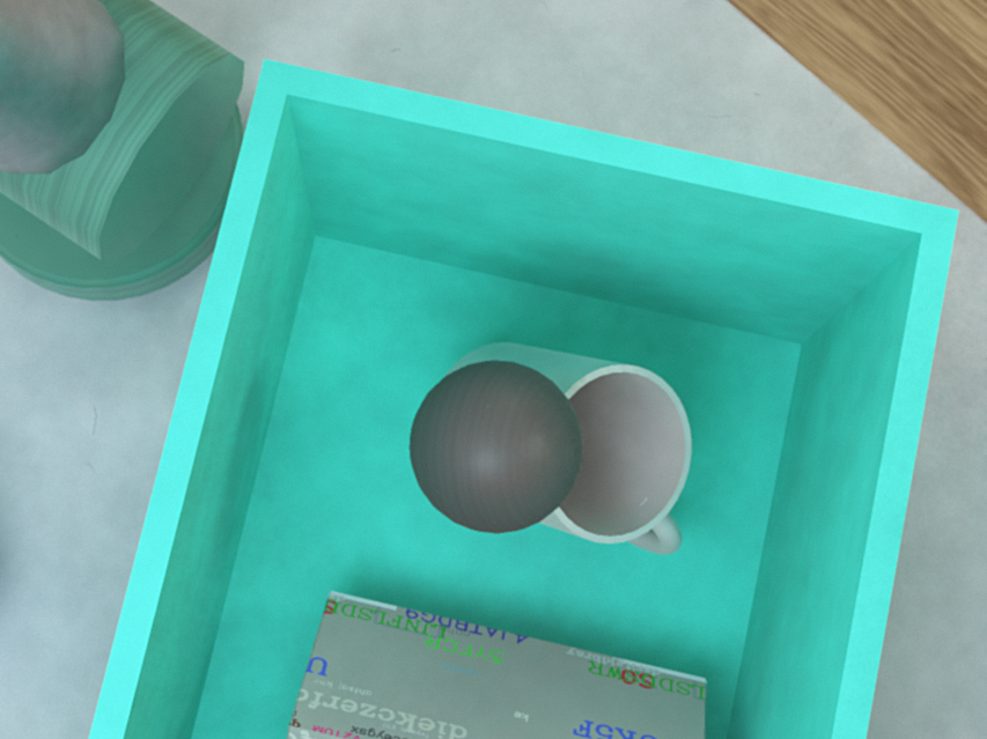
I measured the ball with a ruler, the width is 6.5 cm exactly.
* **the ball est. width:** 6.5 cm.
